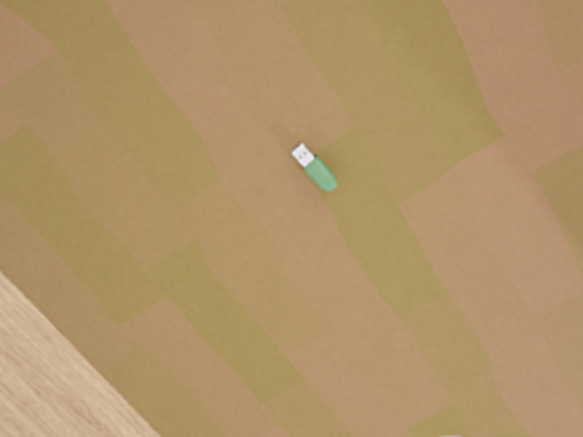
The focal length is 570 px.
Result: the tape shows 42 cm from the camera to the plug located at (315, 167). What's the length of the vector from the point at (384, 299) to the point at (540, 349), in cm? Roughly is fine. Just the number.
15
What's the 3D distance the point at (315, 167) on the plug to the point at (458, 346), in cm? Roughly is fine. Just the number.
21
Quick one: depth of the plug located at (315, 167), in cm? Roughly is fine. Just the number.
42
